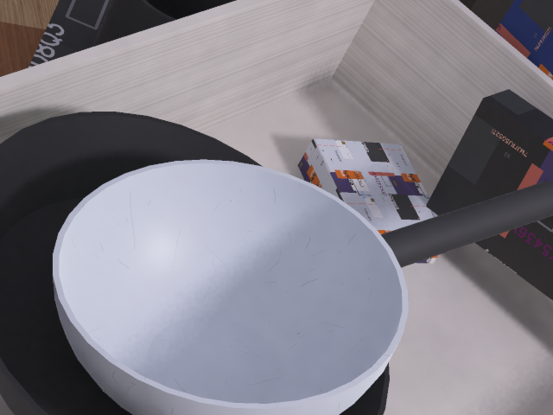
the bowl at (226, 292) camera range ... 77.9 cm
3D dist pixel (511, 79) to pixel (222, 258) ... 32 cm
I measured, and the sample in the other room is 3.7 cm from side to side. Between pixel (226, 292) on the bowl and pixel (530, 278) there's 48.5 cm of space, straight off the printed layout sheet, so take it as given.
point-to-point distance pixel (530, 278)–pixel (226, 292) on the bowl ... 48.5 cm
